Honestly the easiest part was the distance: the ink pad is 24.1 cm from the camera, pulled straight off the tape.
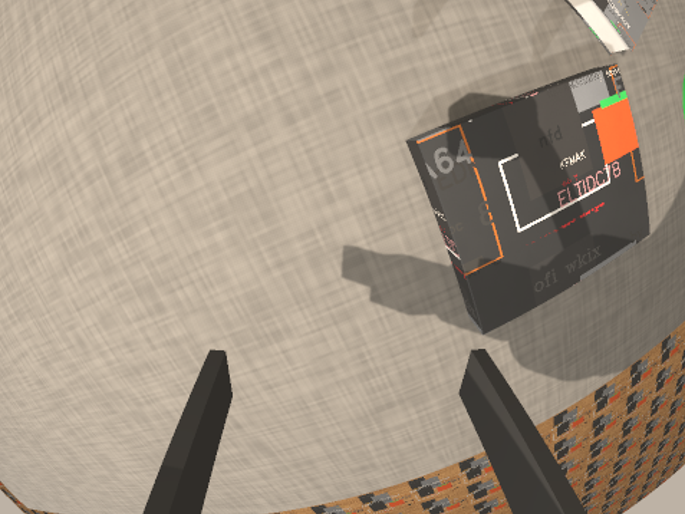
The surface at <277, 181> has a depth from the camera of 20.8 cm.
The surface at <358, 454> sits 28.6 cm from the camera.
